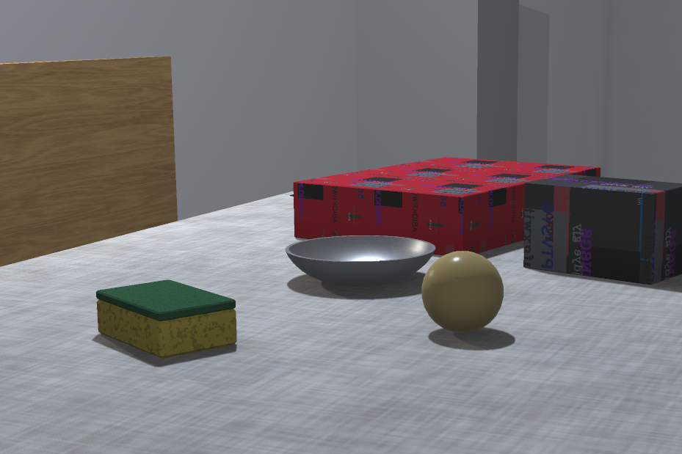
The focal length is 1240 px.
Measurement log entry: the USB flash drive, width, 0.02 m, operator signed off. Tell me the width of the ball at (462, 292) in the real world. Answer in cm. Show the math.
Depth: about 84.1 cm
Opposite edges: (421, 291), (503, 291)
Apparent size = 503 - 421 = 82 px
Real size = depth * apparent size / focal length = 84.1 * 82 / 1240 = 5.6 cm
